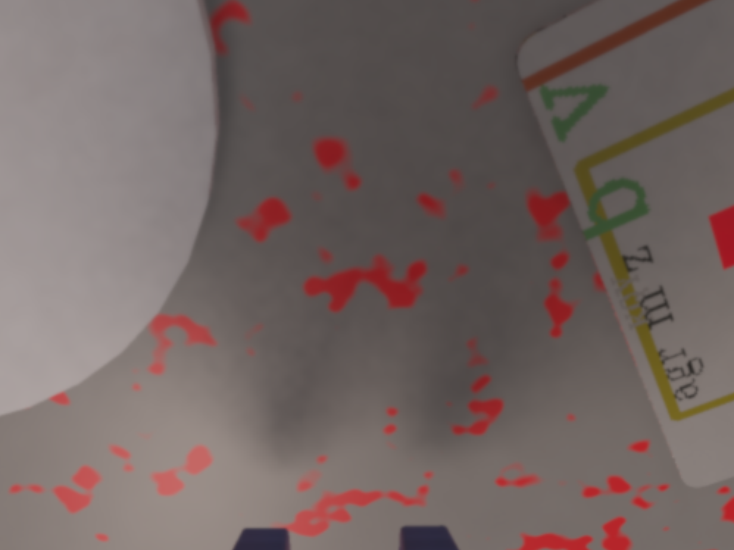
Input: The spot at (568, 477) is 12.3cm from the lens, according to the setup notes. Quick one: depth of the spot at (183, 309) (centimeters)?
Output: 9.9
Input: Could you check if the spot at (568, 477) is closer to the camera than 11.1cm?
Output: No.
